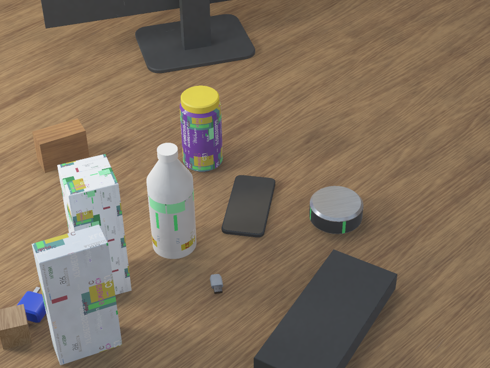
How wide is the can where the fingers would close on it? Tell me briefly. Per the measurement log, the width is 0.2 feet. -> Using the given value, 0.2 feet.
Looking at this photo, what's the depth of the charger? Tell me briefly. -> 3.3 feet.
